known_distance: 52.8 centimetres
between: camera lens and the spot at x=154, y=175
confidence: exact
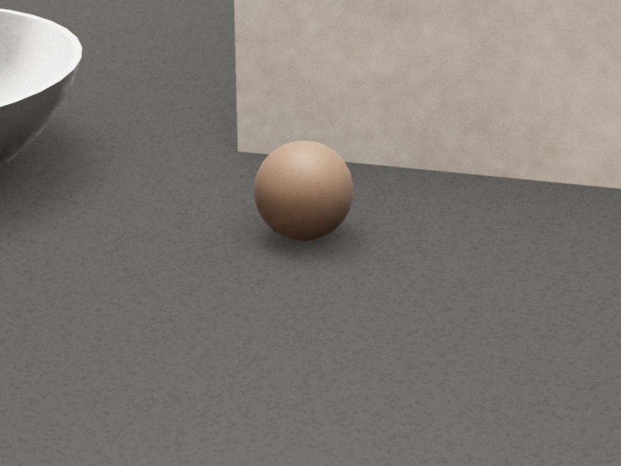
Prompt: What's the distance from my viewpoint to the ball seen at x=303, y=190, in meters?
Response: The camera is 0.458 m from the ball seen at x=303, y=190.

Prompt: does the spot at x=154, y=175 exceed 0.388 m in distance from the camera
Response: Yes.

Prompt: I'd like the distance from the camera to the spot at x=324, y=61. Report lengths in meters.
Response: That's 0.525 m.

